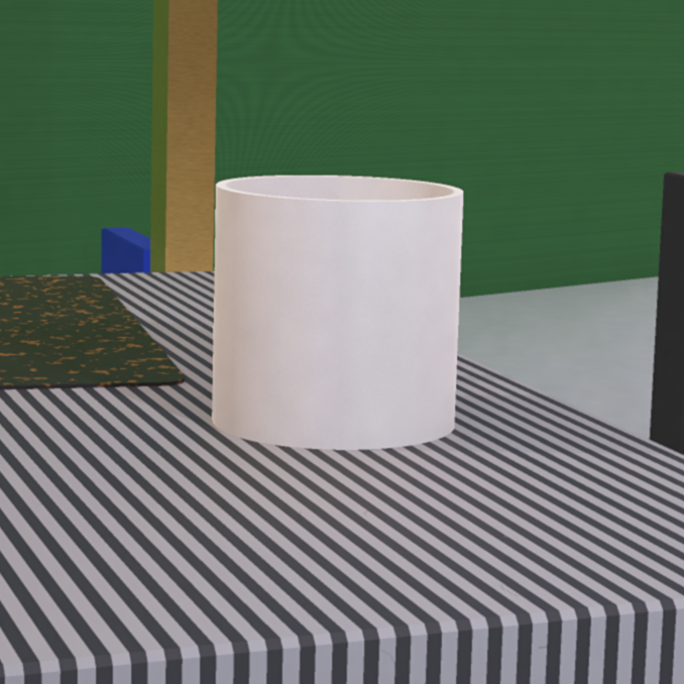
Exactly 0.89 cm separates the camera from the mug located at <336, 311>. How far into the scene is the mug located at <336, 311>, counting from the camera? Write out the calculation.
0.89 cm can't be right, so I'll go by the picture.
Physical span ≈ 8.2 cm
Endpoints: (214, 309), (458, 315)
Span in pixels = √((458 − 214)² + (315 − 309)²) = 244 px
Focal length ≈ 1980 px
Distance = focal length × physical span / span in pixels = 1980 × 8.2 / 244 = 66.5 cm
